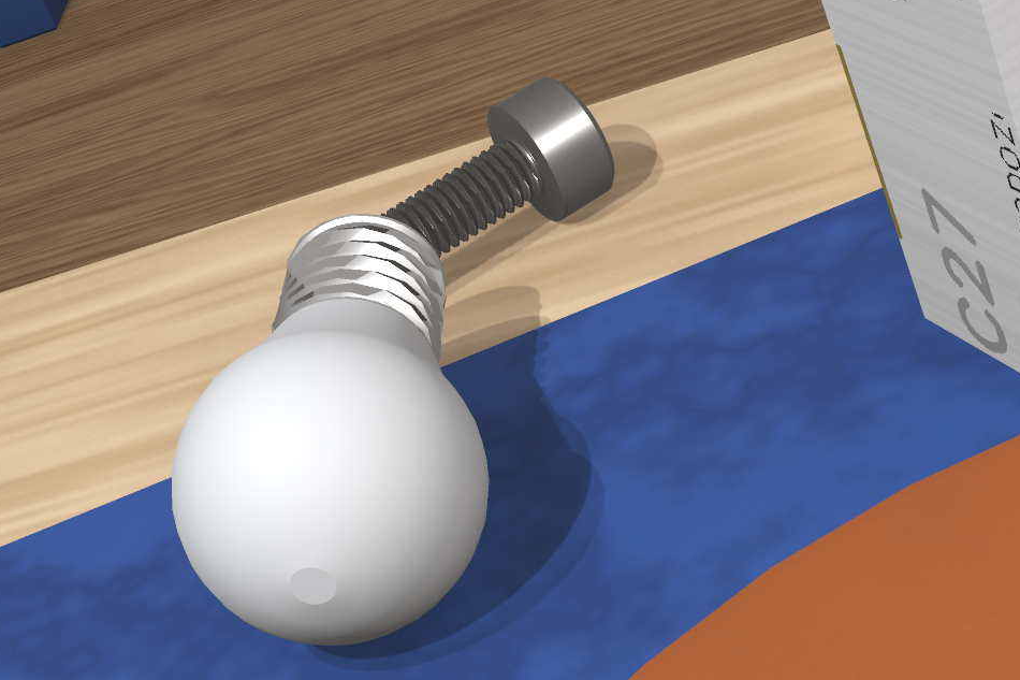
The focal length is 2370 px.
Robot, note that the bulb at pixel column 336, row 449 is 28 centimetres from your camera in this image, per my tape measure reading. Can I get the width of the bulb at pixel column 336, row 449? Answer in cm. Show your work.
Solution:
Depth ≈ 28.0 cm, as given
Opposite edges: (172, 469), (464, 403)
Apparent size = √((464 - 172)² + (469 - 403)²) = 299 px
True size = depth · apparent size / focal length = 28.0 · 299 / 2370 = 3.5 cm
